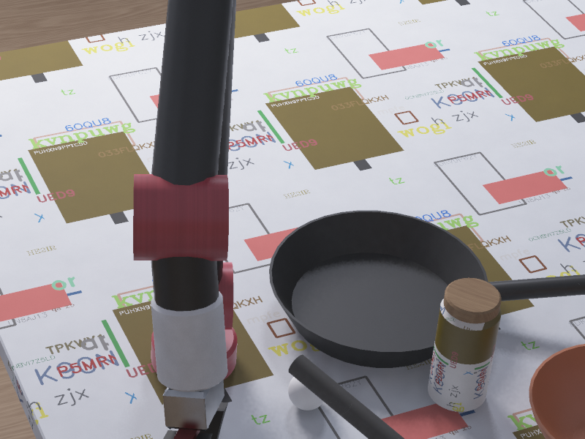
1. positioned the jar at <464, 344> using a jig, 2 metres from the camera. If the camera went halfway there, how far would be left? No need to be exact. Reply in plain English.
It works out to 1 metre.
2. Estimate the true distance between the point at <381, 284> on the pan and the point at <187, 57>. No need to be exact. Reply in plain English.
0.8 metres
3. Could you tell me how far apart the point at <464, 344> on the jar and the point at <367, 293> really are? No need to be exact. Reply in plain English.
I get 0.3 metres.
